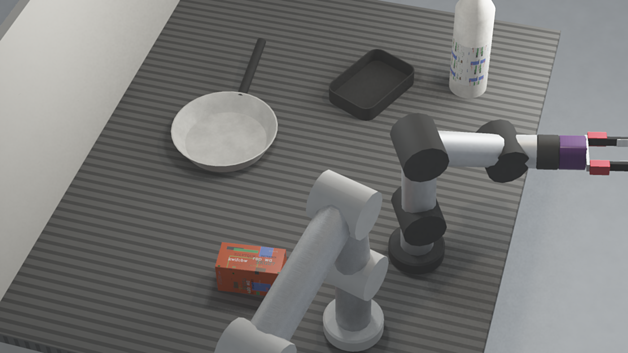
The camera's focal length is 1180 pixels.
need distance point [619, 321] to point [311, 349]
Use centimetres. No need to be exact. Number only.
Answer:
124
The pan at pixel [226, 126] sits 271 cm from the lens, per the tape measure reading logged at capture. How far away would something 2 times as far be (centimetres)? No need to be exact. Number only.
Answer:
542
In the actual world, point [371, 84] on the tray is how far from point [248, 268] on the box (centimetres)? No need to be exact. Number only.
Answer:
67
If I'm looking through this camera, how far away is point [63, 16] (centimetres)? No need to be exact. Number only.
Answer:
241
